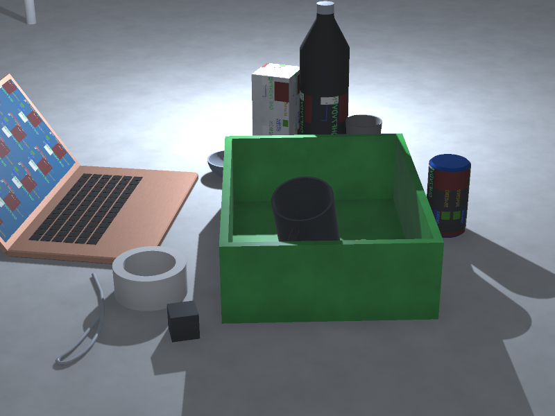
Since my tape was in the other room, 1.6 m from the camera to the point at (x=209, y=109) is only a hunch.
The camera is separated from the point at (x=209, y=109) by 2.16 m.
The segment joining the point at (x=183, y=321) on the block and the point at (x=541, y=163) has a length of 0.86 m.
